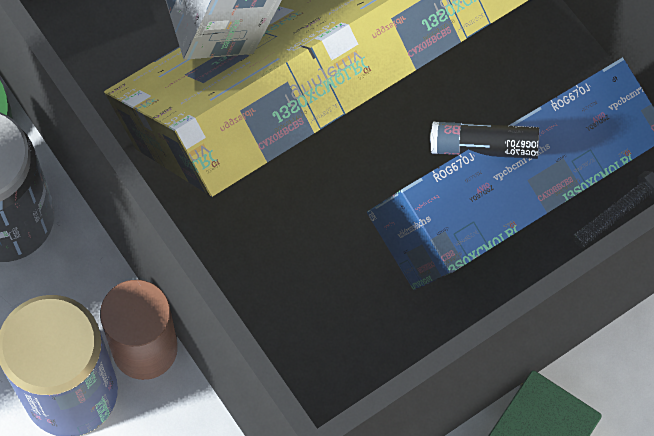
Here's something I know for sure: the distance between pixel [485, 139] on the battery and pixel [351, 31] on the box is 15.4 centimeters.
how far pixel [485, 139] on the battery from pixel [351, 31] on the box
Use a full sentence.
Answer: Going straight from pixel [485, 139] on the battery to pixel [351, 31] on the box covers 15.4 centimeters.
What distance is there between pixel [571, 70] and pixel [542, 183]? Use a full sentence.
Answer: Measured in 3D, the distance from pixel [571, 70] to pixel [542, 183] is 25.5 centimeters.
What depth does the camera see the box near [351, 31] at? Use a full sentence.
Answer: The distance between the lens and the box near [351, 31] is 152.8 centimeters.
